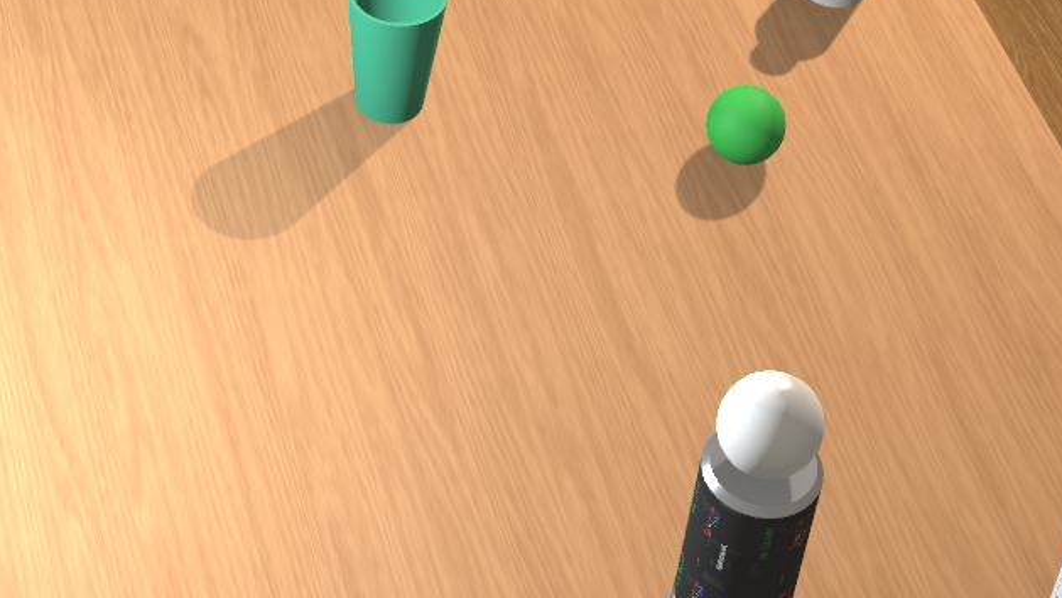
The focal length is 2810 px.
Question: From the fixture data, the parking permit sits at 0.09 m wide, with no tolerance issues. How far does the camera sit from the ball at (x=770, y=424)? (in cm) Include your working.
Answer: Physical span ≈ 5.5 cm
Endpoints: (716, 424), (823, 424)
Apparent span = 823 − 716 = 107 px
Depth = focal length × physical span ÷ apparent span = 2810 × 5.5 ÷ 107 = 144.4 cm
